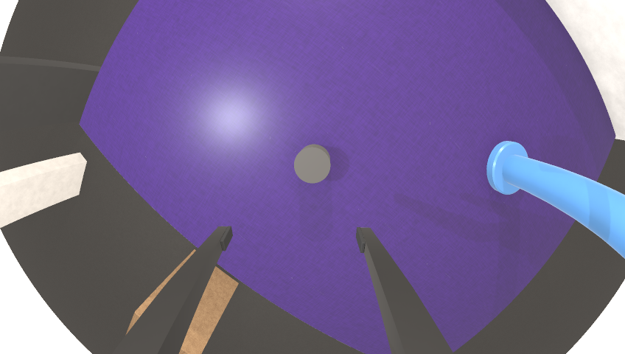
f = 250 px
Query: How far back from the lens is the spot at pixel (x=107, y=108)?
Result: 364 millimeters
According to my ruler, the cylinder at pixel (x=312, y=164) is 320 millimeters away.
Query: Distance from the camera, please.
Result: 320 millimeters
